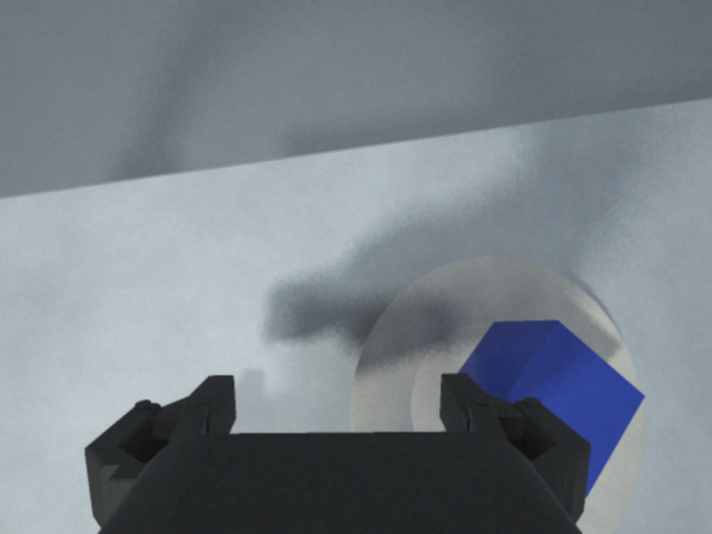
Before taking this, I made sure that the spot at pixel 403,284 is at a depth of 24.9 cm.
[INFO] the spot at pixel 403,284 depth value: 24.9 cm
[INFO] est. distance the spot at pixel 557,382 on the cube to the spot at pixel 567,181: 15.8 cm
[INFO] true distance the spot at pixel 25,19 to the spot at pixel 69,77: 23.3 cm
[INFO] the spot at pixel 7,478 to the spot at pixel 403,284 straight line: 23.7 cm
